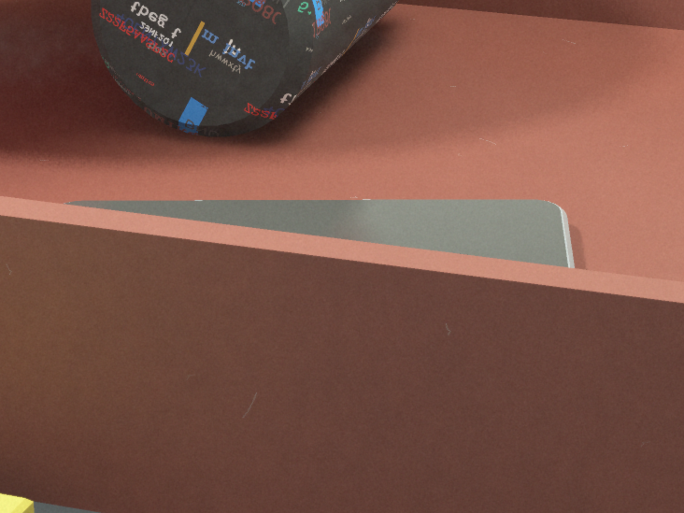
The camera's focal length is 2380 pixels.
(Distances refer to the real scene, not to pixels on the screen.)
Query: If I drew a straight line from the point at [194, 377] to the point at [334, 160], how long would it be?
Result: 0.235 m
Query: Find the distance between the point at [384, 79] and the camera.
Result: 0.841 m
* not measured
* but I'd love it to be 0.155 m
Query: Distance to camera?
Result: 0.841 m
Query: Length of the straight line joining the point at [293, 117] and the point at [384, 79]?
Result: 0.048 m
